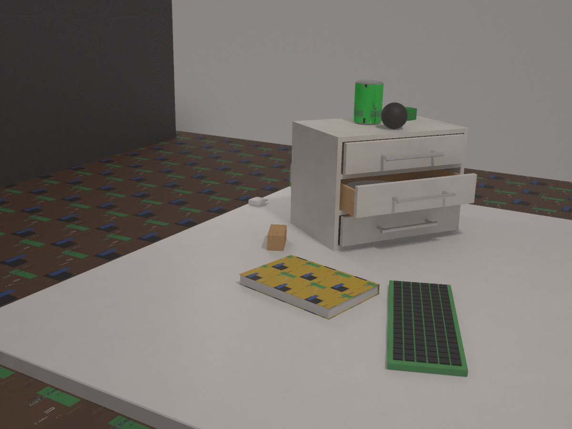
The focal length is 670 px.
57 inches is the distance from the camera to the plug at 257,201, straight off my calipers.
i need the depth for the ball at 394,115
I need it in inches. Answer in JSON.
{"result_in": 46.9}
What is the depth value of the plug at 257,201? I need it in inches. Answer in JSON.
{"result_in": 57}
